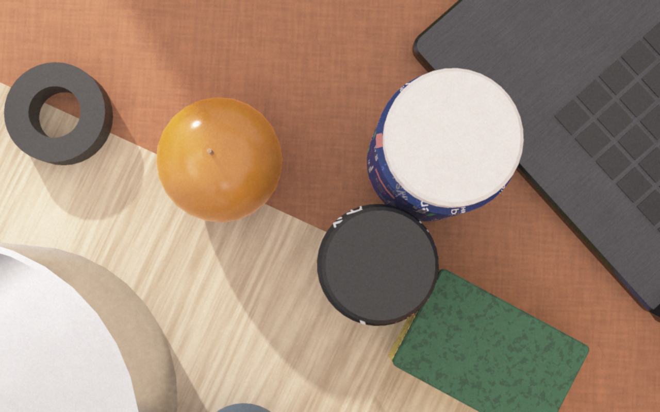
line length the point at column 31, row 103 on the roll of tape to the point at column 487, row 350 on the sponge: 12.4 in
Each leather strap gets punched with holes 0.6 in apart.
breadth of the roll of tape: 2.6 in
